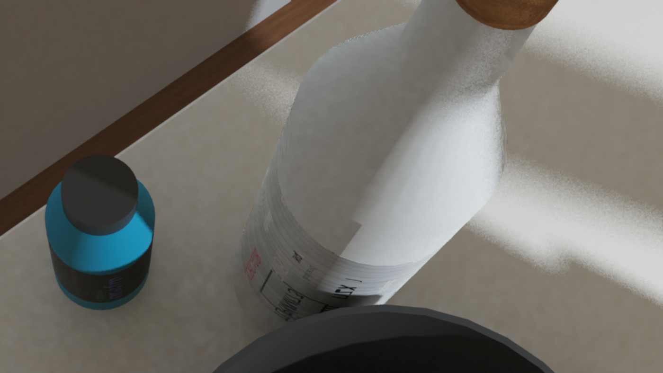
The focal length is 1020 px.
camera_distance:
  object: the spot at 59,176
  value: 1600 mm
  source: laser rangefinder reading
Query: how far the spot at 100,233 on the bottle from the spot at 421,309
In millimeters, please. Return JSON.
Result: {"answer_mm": 172}
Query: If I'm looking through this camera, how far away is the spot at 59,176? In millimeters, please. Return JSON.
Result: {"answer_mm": 1600}
